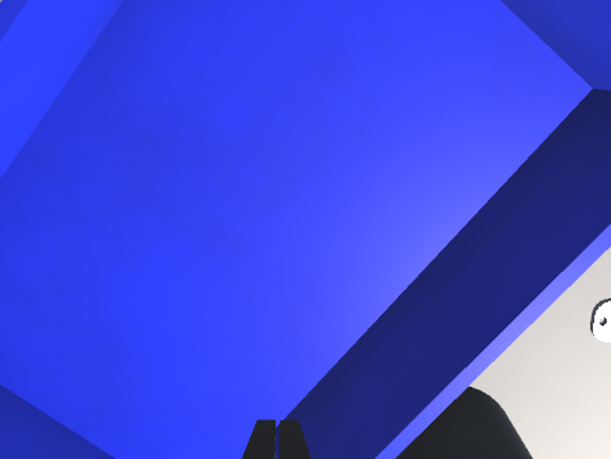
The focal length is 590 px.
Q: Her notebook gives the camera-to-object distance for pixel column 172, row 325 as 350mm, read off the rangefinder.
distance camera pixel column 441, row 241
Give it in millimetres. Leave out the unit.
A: 340
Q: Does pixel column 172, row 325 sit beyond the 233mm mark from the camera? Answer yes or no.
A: yes
